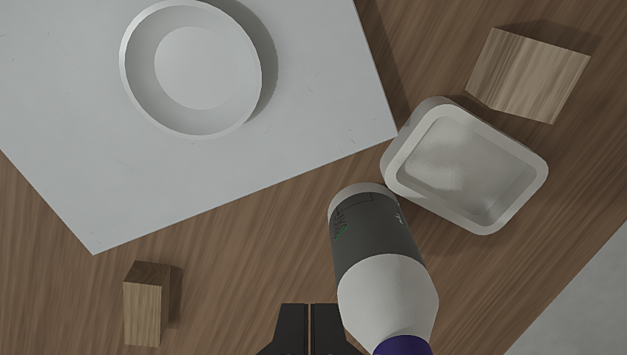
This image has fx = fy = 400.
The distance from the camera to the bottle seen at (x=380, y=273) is 0.21 m.
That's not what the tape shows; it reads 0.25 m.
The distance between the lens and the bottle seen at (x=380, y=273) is 0.25 m.
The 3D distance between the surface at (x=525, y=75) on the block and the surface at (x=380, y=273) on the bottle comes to 0.16 m.
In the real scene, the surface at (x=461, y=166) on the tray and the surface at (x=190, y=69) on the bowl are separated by 0.23 m, point to point.
